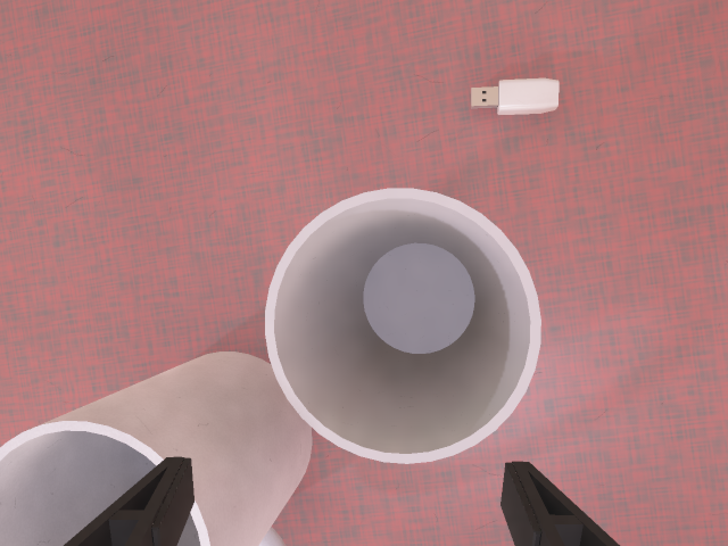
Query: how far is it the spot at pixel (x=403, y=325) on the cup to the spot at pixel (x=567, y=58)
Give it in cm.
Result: 14
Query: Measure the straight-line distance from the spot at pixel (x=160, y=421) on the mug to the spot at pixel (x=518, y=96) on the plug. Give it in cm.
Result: 19.1
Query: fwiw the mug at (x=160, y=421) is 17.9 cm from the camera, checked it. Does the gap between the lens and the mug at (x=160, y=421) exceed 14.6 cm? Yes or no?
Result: yes
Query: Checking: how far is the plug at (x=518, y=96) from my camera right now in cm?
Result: 24
